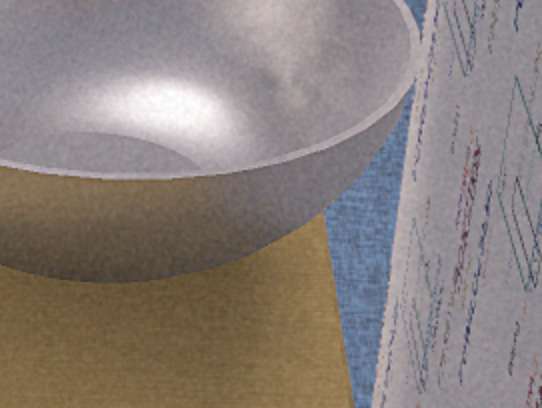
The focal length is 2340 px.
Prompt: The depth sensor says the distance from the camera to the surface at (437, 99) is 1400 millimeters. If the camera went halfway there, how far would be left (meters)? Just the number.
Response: 0.7

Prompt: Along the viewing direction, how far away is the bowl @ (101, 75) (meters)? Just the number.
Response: 0.774

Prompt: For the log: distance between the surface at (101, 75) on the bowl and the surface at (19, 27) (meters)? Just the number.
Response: 0.031

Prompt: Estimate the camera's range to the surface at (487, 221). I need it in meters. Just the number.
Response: 1.23

